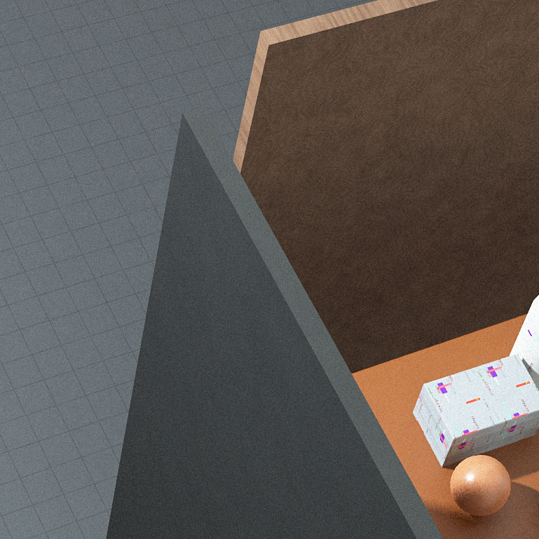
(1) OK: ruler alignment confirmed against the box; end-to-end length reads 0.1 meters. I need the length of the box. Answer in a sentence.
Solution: The answer is 0.1 meters.
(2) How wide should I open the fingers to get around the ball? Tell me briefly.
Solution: 0.05 meters wide.
